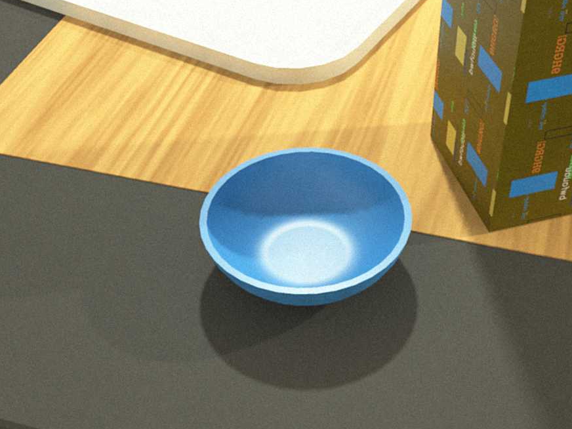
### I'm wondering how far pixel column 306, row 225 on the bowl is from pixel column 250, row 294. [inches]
I'd say 1.7in.

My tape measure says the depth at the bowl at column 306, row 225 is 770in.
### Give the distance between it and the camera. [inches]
About 16.1in, going by the photo. Is 770in a typo?

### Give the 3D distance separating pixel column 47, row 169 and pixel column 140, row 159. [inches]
~1.8in

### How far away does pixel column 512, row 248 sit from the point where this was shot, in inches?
Close to 15.6in.

